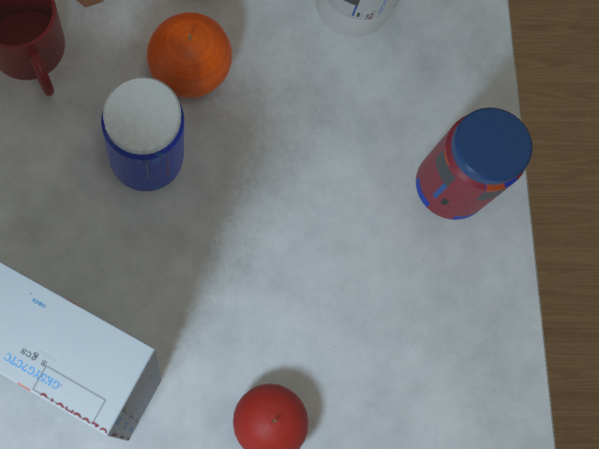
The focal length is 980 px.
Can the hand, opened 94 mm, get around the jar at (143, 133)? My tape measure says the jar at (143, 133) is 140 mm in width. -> no
